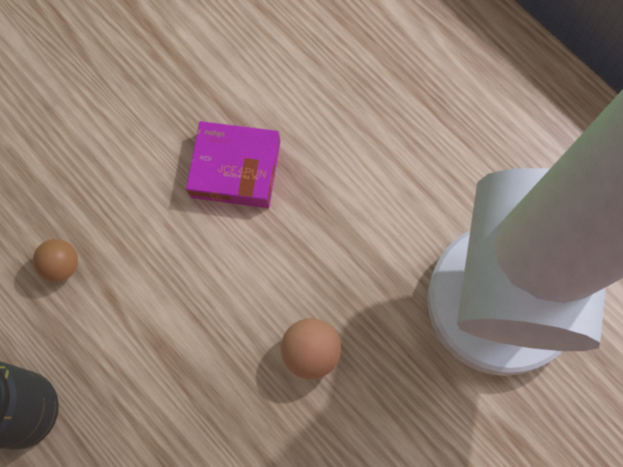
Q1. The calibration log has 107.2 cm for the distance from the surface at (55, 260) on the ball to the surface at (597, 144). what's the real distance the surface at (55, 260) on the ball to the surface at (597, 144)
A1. 107.2 cm

